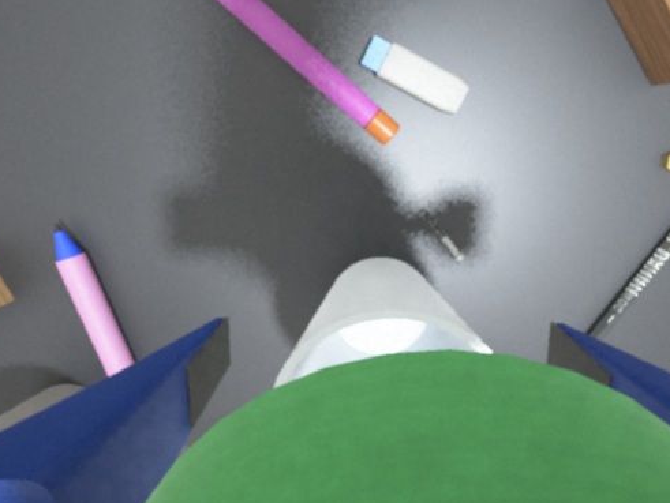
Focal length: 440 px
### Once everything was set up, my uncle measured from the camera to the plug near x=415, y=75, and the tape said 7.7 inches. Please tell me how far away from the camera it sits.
7.7 inches

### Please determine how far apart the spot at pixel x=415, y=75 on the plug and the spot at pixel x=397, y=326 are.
5 inches

